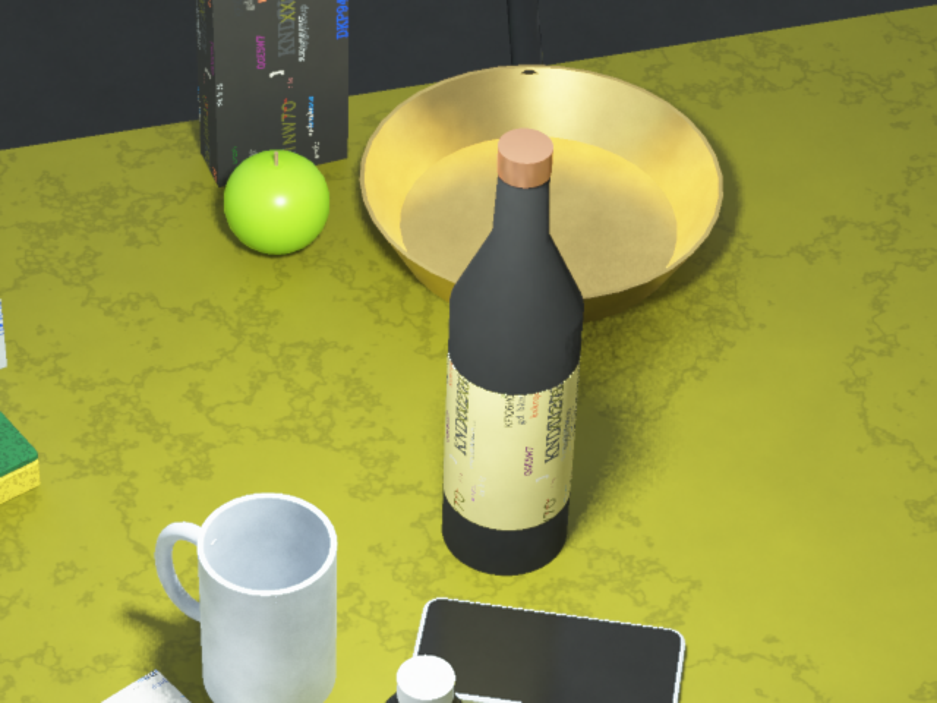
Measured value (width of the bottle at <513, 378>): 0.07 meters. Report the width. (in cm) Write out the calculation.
Physical span = 7.0 cm, as given
There's nothing to calculate: the width is 7.0 cm.
